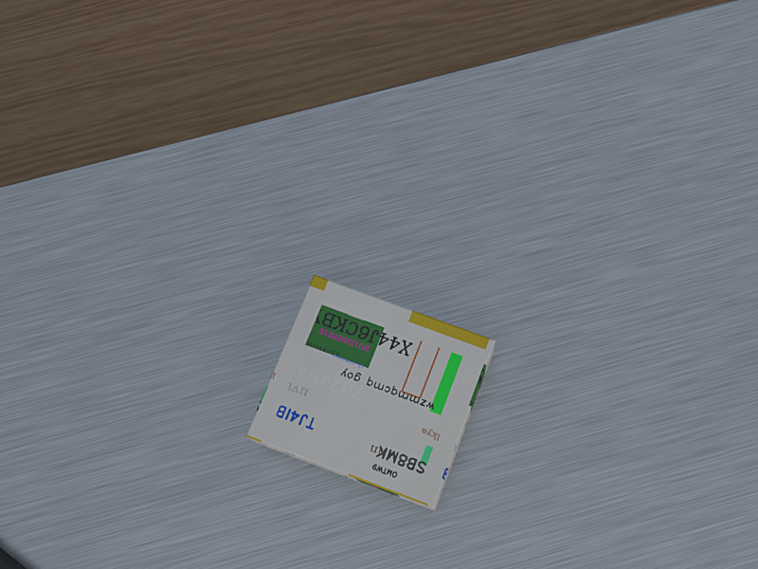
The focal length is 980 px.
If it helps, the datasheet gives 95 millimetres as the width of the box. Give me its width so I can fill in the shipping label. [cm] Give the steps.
Physical size ≈ 9.5 cm (given)
No estimate is needed, so the answer is 9.5 cm.
